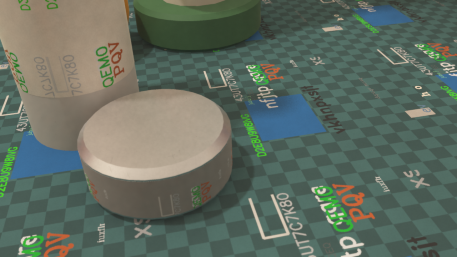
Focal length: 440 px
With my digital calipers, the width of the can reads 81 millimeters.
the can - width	81 millimeters
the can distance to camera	230 millimeters
